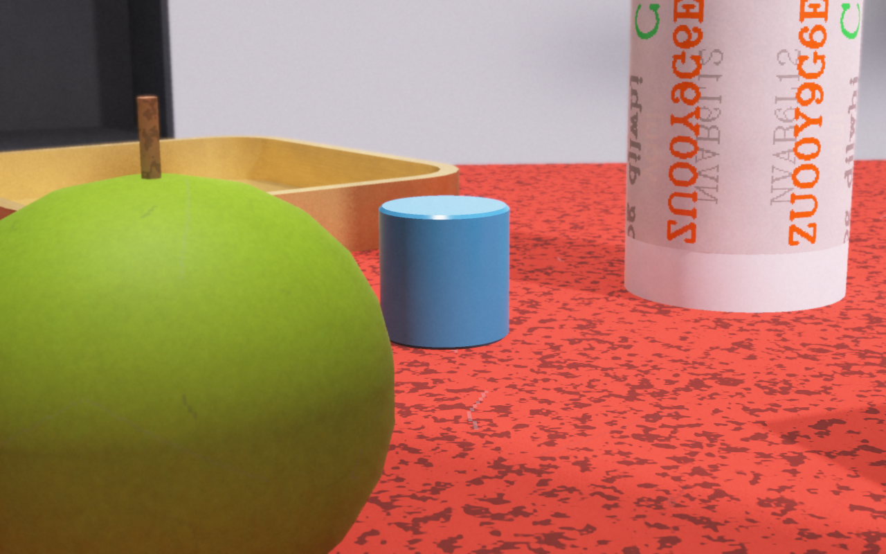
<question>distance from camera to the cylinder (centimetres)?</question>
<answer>Approximately 29.8cm.</answer>
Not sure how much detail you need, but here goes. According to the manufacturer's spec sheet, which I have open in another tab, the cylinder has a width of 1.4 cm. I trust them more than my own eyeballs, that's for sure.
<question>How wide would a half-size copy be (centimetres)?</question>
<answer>0.7cm.</answer>
